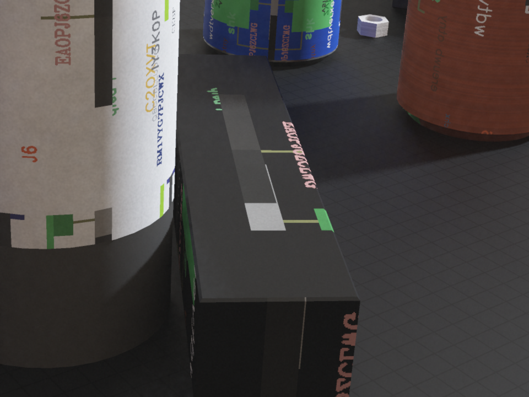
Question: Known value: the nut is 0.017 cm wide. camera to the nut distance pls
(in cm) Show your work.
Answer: 0.017 cm can't be right, so I'll go by the picture.
True span ~ 1.7 cm
Edges: (357, 24), (387, 28)
Span in the image = sqrt((387 - 357)**2 + (28 - 24)**2) = 30 px
Focal length ~ 1100 px
Distance from the camera = focal length * true span / span in the image = 1100 * 1.7 / 30 = 62.3 cm
